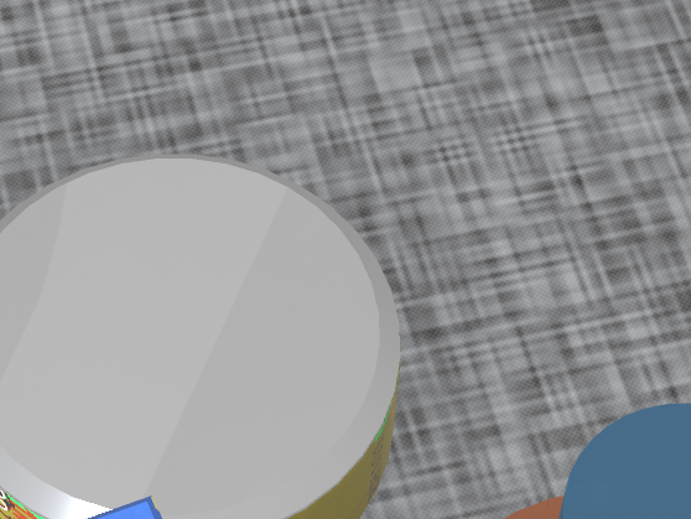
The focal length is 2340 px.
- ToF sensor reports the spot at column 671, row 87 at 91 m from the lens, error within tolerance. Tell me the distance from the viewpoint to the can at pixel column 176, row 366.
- 0.424 m
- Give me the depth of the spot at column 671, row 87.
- That 91 m doesn't fit this picture. I'd estimate 0.508 m.
